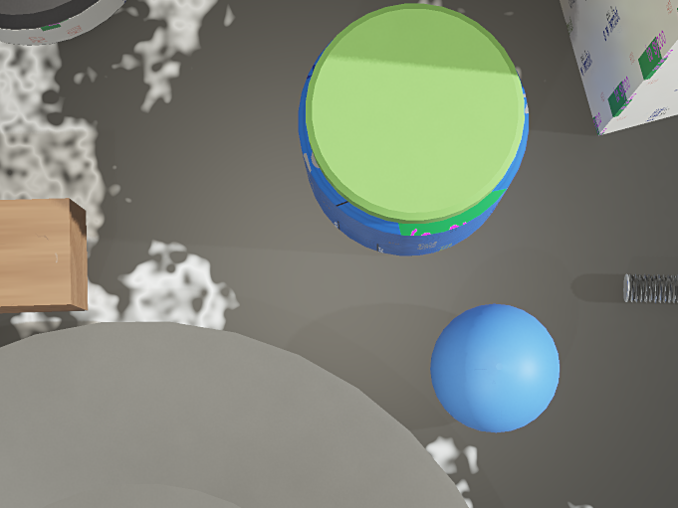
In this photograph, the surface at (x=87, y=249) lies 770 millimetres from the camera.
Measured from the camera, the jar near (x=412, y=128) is 655 millimetres away.
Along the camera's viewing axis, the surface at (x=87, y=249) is 770 millimetres out.
